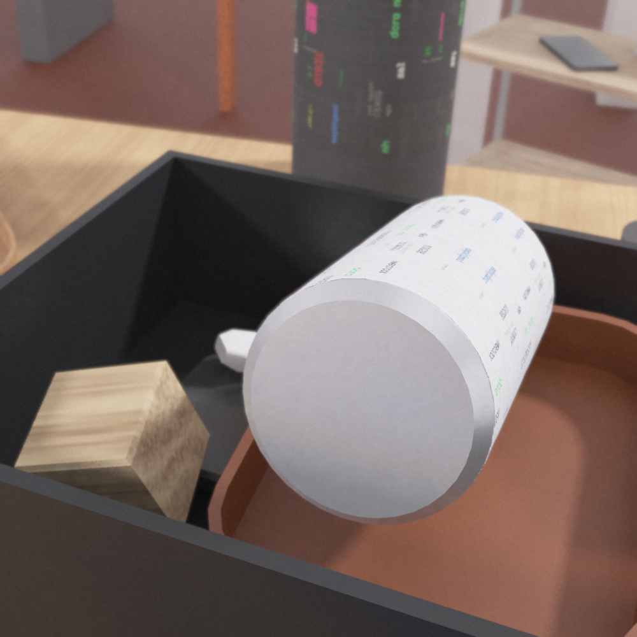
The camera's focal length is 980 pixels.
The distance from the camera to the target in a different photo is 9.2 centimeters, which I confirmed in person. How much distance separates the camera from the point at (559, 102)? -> around 320.1 centimeters
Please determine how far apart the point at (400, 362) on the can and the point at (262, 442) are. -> around 4.5 centimeters
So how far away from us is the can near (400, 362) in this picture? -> around 23.4 centimeters
